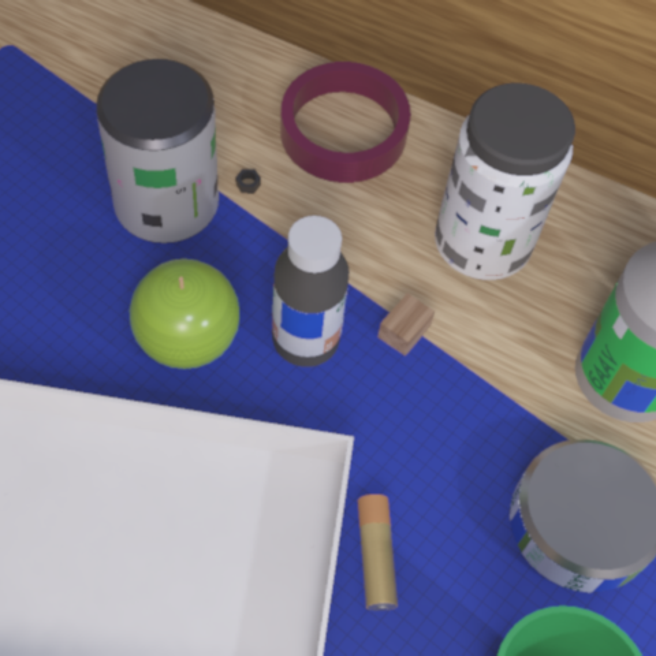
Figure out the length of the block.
34 millimetres
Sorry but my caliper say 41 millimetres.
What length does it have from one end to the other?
41 millimetres
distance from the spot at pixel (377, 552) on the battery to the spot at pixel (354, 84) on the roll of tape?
440 millimetres
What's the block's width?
29 millimetres
